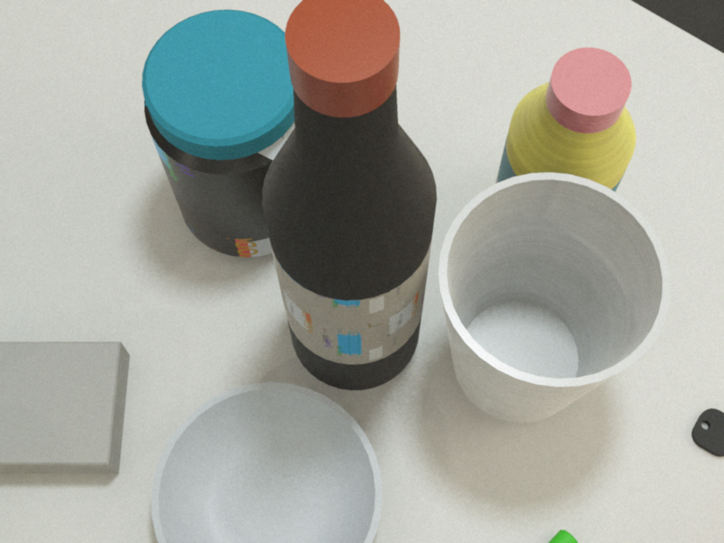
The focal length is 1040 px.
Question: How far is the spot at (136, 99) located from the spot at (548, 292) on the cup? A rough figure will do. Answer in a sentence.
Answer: Going straight from the spot at (548, 292) on the cup to the spot at (136, 99) covers 23 cm.

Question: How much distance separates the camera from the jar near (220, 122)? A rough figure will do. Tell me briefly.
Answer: The depth of the jar near (220, 122) is 40 cm.

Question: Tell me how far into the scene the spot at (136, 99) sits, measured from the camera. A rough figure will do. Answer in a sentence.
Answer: The distance from the camera to the spot at (136, 99) is 53 cm.

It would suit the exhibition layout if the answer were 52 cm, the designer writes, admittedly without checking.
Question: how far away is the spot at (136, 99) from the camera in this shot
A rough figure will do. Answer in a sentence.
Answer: In camera coordinates, the spot at (136, 99) has a depth of 53 cm.

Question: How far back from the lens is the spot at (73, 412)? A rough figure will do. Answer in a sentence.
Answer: The distance from the camera to the spot at (73, 412) is 45 cm.

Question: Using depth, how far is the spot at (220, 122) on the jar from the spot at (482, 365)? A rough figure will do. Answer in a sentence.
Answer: The Euclidean distance from the spot at (220, 122) on the jar to the spot at (482, 365) measures 14 cm.

